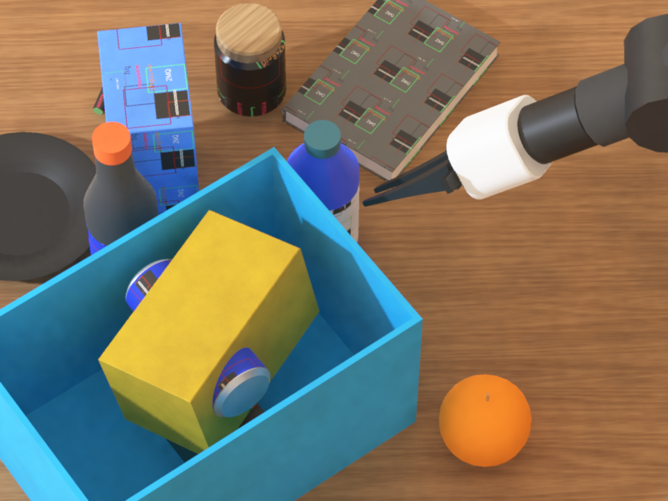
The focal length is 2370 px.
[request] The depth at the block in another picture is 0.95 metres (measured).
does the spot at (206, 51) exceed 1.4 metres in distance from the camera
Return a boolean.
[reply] True
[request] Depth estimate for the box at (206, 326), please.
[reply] 1.84 metres.
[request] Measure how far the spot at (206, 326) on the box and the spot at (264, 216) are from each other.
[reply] 0.18 metres.
